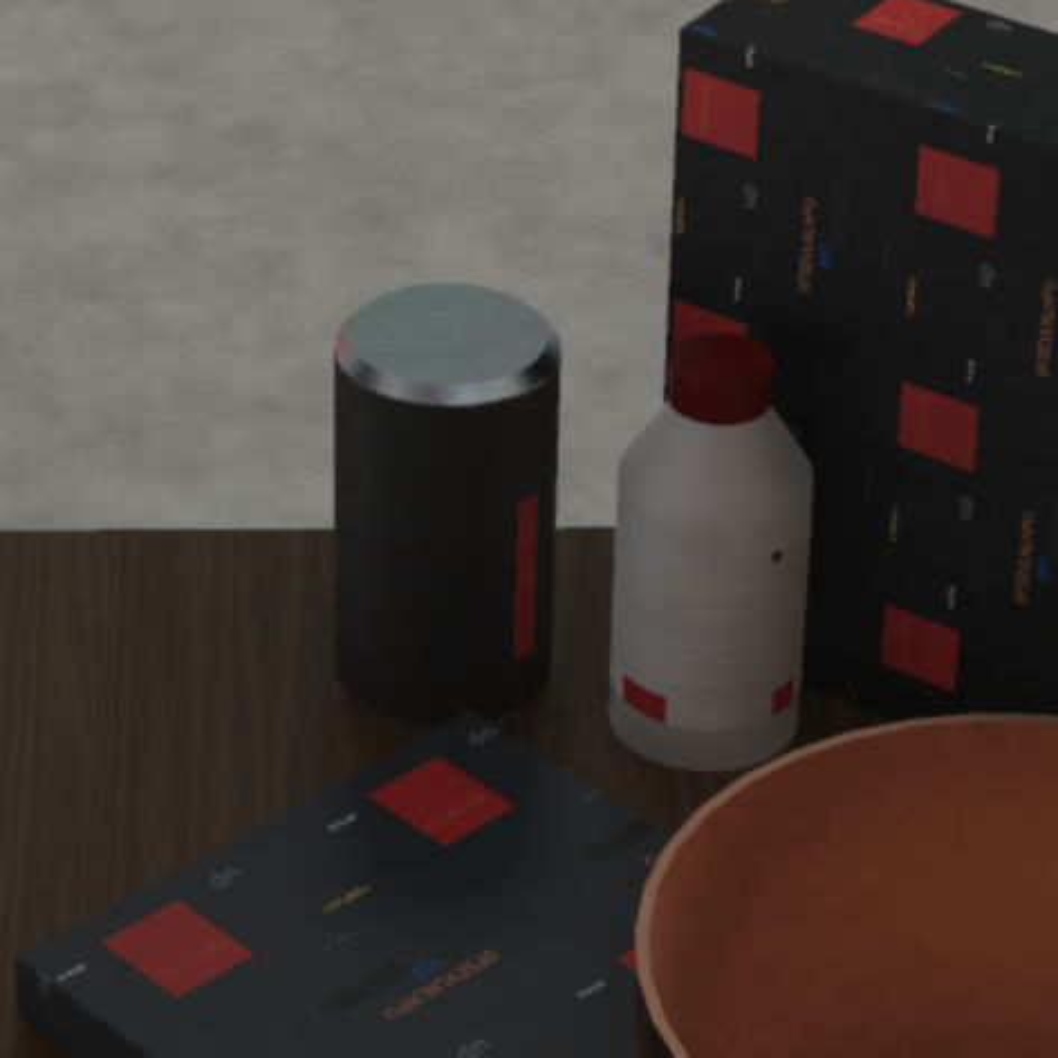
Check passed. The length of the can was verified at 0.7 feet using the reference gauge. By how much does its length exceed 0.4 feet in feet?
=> 0.3
